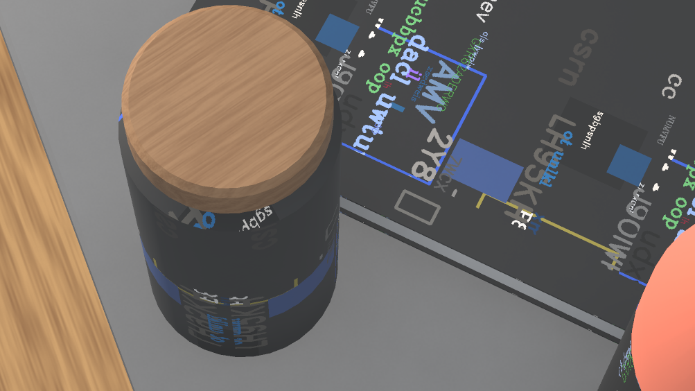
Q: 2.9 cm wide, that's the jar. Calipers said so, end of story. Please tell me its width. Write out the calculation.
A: Physical size = 2.9 cm (given)
There's nothing to calculate: the width is 2.9 cm.
